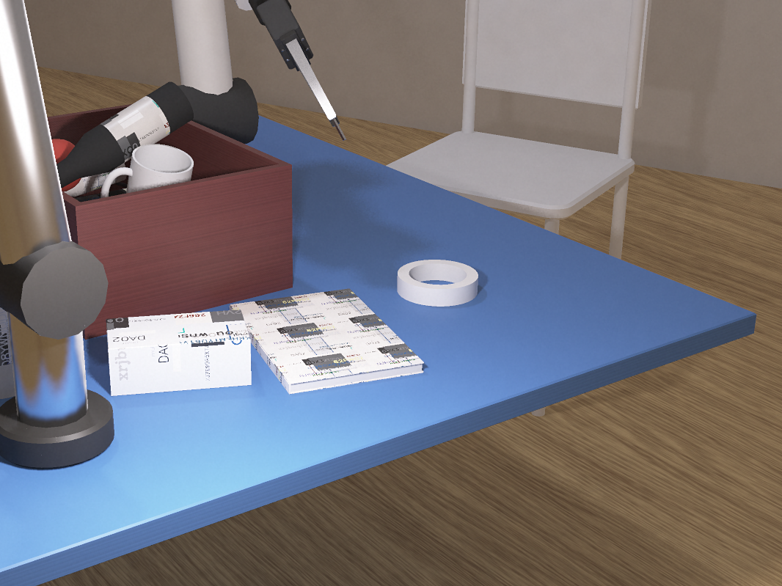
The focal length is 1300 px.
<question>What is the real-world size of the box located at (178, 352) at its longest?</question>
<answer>Around 0.15 m.</answer>
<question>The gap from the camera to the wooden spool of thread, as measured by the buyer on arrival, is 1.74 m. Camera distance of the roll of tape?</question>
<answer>Around 1.66 m.</answer>
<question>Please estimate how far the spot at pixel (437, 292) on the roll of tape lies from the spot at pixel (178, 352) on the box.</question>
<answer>Around 0.39 m.</answer>
